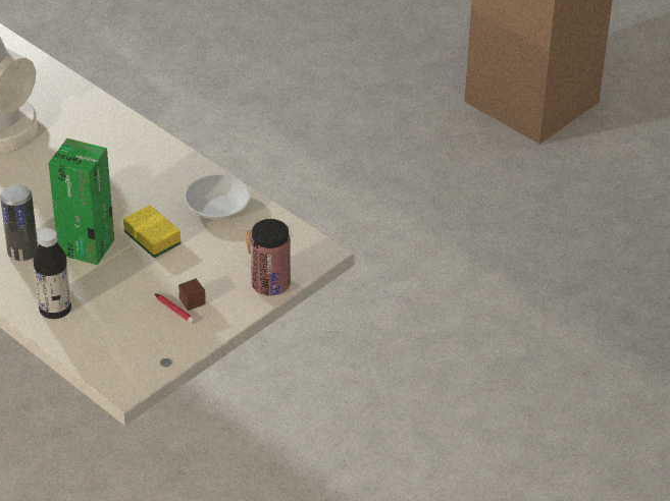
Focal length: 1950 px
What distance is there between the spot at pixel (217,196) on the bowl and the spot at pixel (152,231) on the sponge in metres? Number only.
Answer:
0.17
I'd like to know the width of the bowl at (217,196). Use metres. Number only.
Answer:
0.11
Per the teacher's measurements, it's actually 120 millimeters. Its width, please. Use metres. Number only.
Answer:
0.12
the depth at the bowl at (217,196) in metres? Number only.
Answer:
3.66
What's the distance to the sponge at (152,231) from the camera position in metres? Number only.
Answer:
3.54
